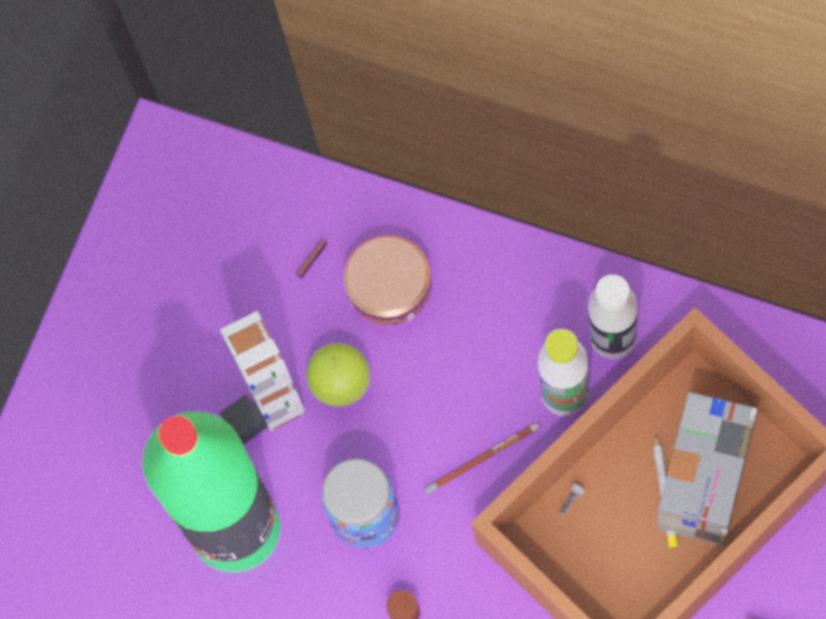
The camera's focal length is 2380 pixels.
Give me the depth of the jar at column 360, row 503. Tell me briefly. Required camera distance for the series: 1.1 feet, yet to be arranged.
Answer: Roughly 7.2 feet.
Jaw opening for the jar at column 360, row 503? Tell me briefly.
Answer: Around 0.2 feet across.
